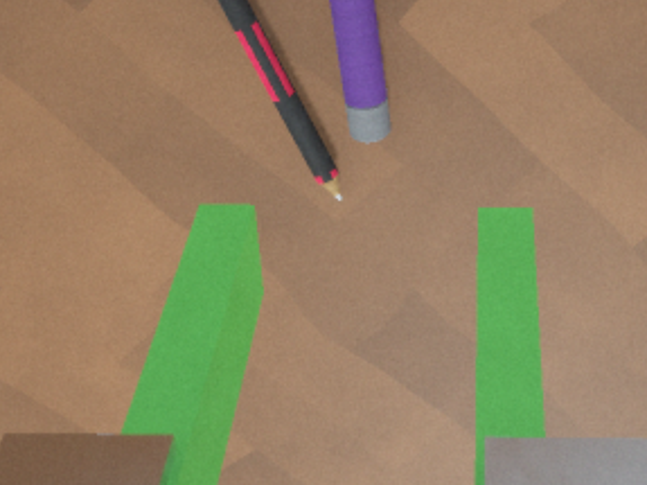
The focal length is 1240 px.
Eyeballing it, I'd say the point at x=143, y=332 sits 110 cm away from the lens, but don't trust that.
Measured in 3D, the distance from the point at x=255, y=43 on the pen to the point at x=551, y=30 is 9 cm.
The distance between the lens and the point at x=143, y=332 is 46 cm.
